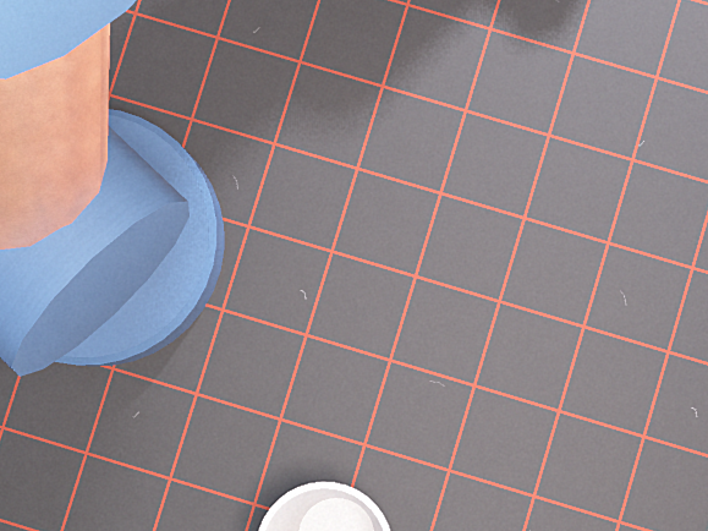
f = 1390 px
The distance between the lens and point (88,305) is 63.9 centimeters.
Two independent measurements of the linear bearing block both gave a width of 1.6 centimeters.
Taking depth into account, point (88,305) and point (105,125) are 10.5 centimeters apart.
